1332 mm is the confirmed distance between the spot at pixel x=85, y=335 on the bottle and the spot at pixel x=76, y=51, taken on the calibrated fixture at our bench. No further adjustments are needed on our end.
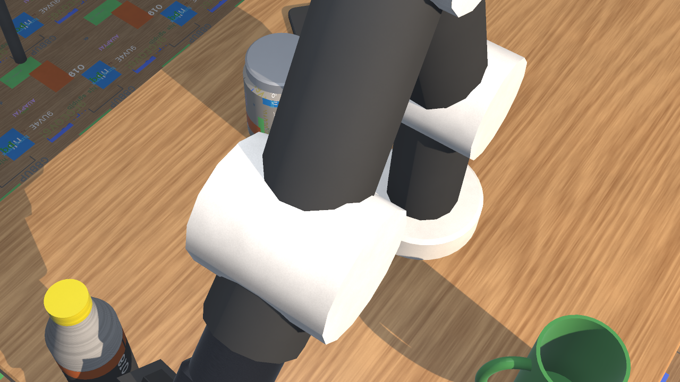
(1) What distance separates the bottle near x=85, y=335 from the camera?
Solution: 524 mm
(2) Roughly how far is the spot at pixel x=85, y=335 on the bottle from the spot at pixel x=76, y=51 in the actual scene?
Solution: 1332 mm
